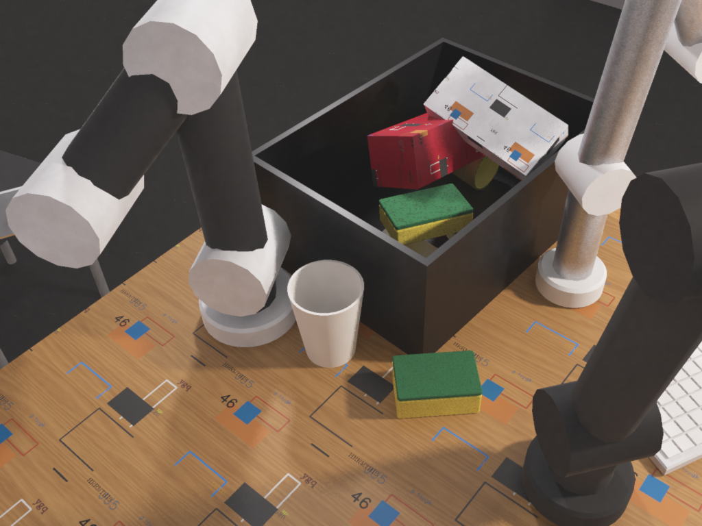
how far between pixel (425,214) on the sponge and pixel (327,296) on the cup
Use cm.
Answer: 15.7
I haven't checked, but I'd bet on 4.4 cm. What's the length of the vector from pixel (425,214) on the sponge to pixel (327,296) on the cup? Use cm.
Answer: 15.7
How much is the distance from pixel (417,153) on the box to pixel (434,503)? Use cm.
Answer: 42
